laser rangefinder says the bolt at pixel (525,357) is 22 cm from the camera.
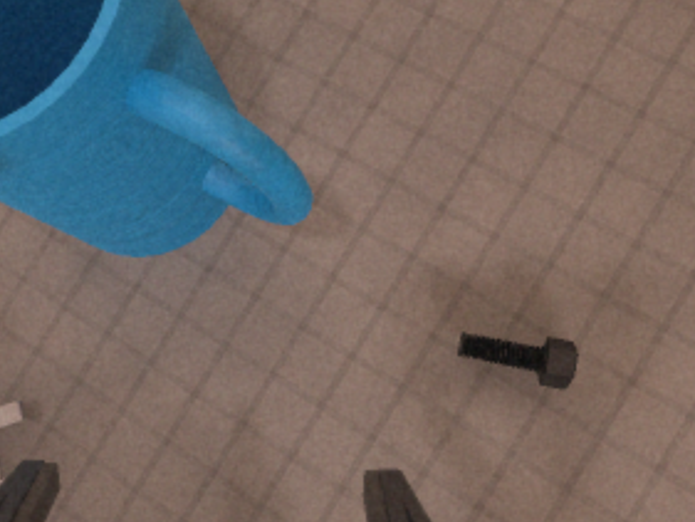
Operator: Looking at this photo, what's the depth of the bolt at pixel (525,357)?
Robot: 22 cm
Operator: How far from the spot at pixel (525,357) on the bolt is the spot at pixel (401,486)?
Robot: 11.9 cm
